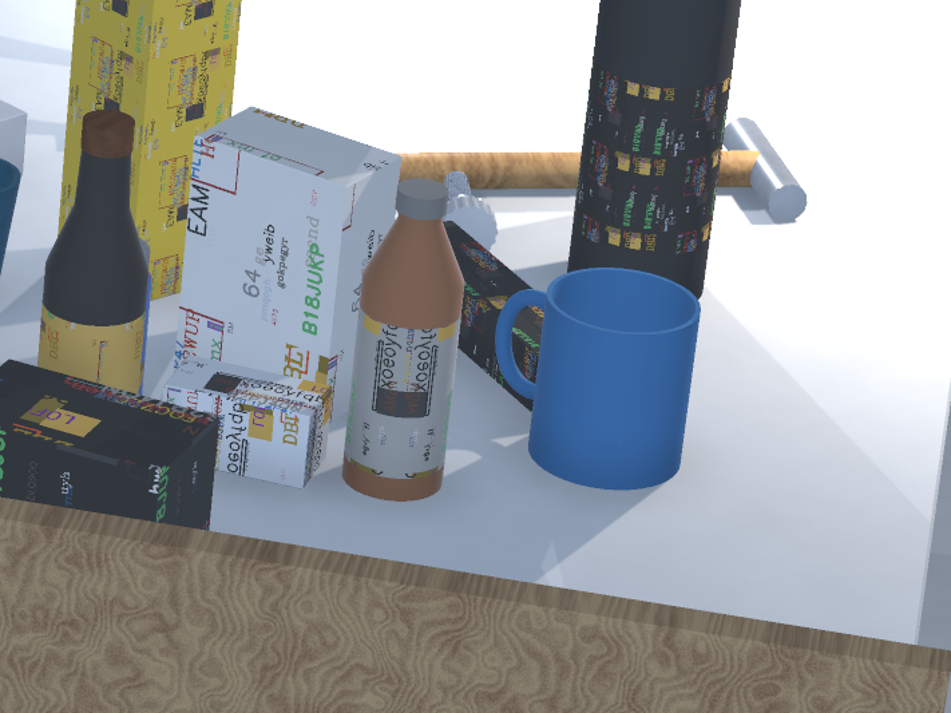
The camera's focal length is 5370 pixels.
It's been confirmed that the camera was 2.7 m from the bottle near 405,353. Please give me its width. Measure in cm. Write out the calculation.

Depth = 270.0 cm (your figure)
Edge pixels: (355, 334), (457, 344)
Apparent span = sqrt((457 - 355)^2 + (344 - 334)^2) = 102 px
Actual span = depth * apparent span / focal length = 270.0 * 102 / 5370 = 5.1 cm
